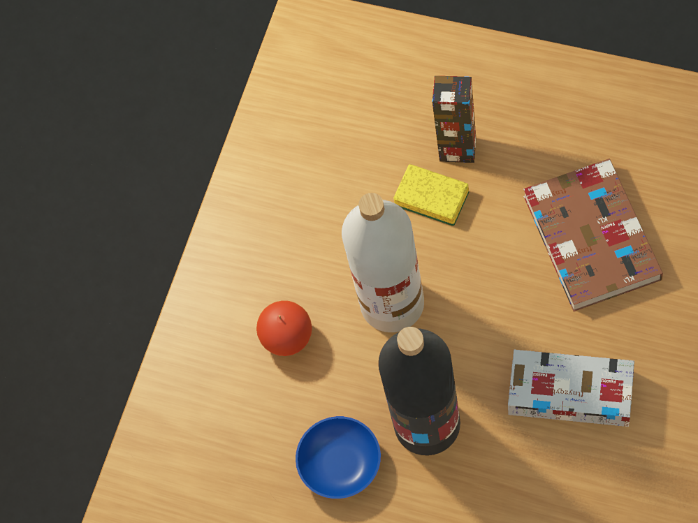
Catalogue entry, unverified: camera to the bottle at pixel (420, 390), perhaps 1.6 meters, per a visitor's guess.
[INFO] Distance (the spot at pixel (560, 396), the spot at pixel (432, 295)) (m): 0.24
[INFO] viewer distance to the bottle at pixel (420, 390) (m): 2.01
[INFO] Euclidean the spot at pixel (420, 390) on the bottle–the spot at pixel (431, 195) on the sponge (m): 0.42
